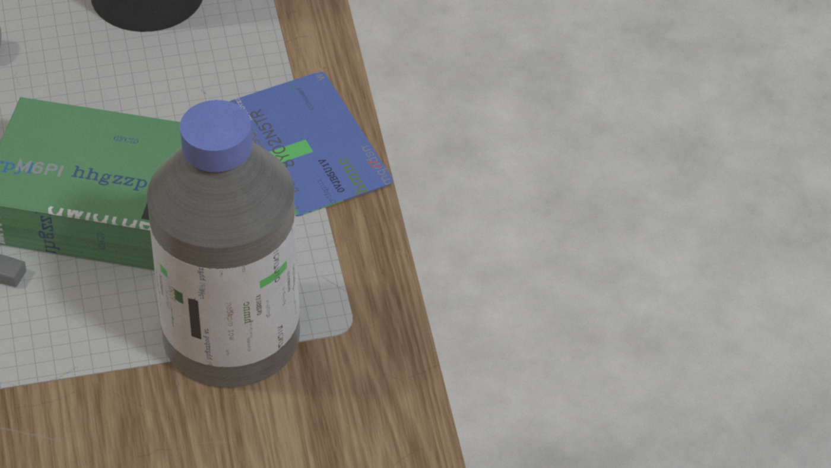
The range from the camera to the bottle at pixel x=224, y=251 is 105.8 cm.
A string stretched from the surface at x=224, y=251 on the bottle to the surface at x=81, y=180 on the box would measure 14.1 cm.
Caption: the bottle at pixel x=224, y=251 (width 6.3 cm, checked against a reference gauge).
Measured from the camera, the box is 117.8 cm away.
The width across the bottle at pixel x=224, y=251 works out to 6.3 cm.
